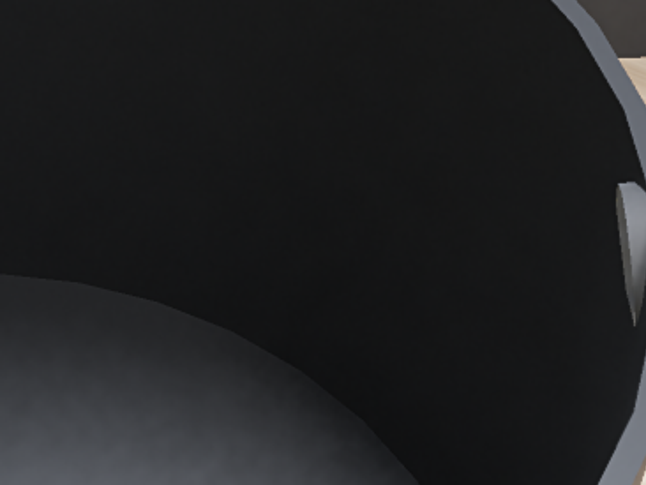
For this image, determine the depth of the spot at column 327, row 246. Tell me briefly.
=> Looks like 323 mm.
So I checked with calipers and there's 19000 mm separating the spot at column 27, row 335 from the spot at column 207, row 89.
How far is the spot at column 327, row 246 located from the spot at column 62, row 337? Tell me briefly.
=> Close to 60 mm.
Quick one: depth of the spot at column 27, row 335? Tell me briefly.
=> Somewhere near 350 mm.
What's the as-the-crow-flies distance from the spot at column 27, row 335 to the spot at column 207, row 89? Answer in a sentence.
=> Roughly 65 mm. The 19000 mm figure must have the wrong number or unit.
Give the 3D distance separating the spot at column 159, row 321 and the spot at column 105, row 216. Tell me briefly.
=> 24 mm
